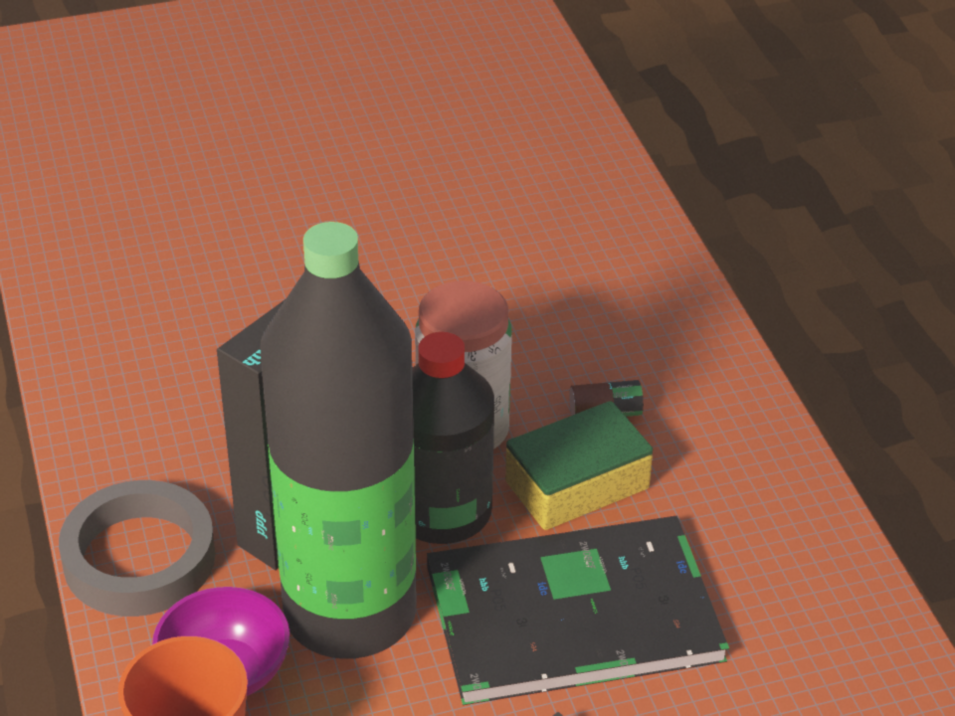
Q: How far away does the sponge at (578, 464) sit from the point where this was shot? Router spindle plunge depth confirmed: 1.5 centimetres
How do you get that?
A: Real size: about 9.7 cm
Edges: (513, 490), (644, 438)
Size in the image = sqrt((644 - 513)^2 + (490 - 438)^2) = 141 px
Focal length: about 1950 px
Depth = focal length * real size / size in the image = 1950 * 9.7 / 141 = 134.1 cm
